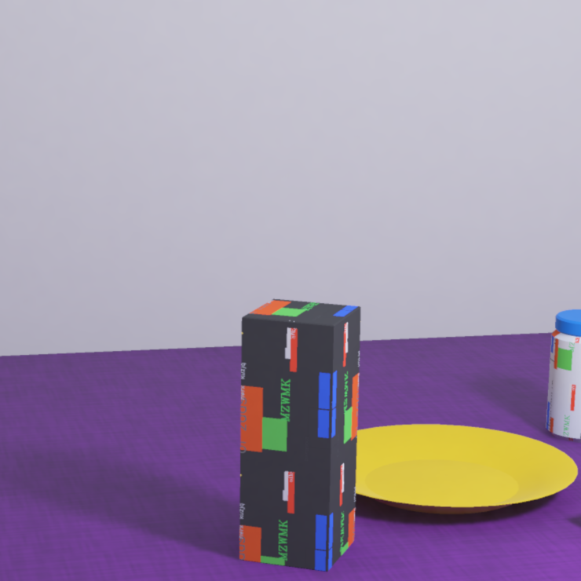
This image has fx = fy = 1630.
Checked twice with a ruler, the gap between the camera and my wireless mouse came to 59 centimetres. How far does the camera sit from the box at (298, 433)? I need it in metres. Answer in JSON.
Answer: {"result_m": 1.23}
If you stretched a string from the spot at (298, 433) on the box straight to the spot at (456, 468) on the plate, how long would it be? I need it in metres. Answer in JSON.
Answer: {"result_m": 0.3}
